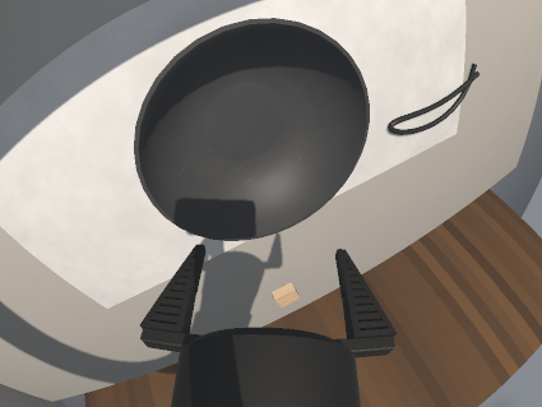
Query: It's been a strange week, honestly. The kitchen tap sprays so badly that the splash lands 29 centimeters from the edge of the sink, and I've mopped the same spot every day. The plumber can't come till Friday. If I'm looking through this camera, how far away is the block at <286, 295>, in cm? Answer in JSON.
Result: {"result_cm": 39.8}
